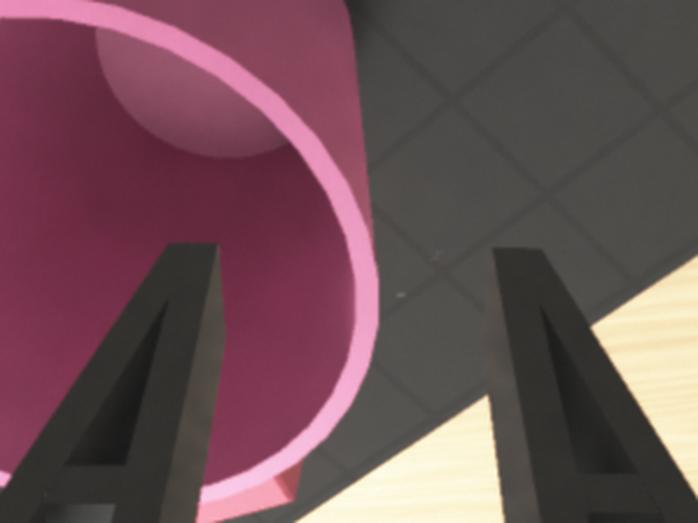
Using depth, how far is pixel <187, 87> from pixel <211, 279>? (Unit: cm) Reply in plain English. roughly 13.8 cm
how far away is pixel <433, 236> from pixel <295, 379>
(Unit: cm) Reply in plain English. Estimated: 8.8 cm.
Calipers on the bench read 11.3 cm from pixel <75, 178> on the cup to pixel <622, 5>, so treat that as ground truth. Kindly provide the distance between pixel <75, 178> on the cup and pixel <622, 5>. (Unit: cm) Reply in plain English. 11.3 cm, going by the figure you gave.
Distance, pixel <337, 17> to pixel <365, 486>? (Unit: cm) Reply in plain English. 14.1 cm
